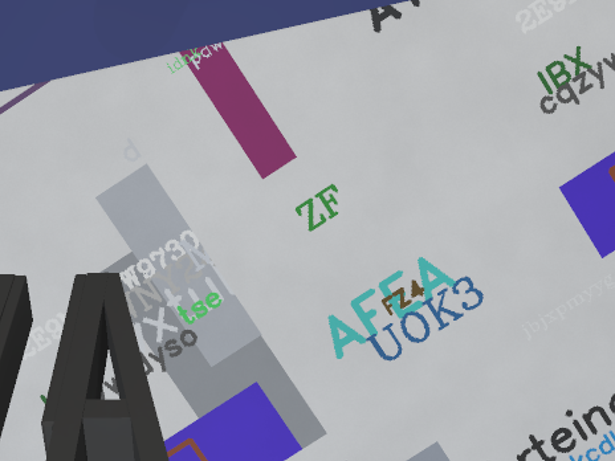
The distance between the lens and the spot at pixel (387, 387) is 42.4 cm.
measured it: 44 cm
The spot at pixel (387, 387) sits 44 cm from the camera.
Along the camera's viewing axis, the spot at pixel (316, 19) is 40.9 cm out.
